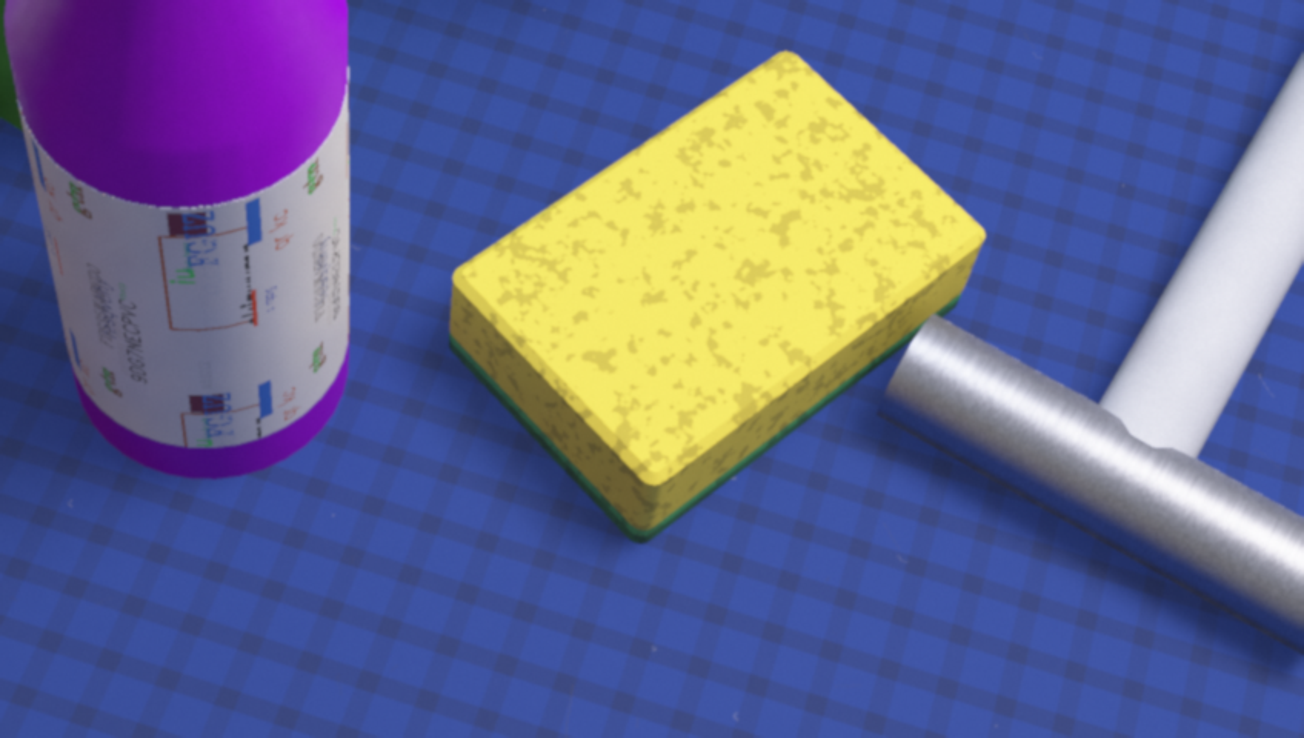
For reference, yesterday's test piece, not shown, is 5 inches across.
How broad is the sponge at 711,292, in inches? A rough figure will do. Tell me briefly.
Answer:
Edge to edge, the sponge at 711,292 spans 3 inches.
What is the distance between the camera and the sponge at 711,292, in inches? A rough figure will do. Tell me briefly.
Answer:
The range from the camera to the sponge at 711,292 is 21 inches.
